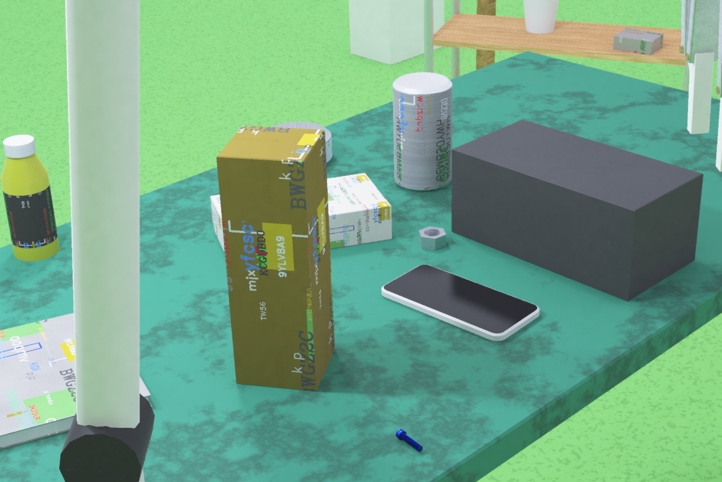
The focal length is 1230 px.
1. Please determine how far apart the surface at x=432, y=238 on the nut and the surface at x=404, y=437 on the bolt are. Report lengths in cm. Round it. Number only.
33
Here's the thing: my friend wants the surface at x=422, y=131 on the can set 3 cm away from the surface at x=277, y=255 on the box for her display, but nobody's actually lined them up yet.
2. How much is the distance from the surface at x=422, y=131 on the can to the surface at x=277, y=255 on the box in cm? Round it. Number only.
42
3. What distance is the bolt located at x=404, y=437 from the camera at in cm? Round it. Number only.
96
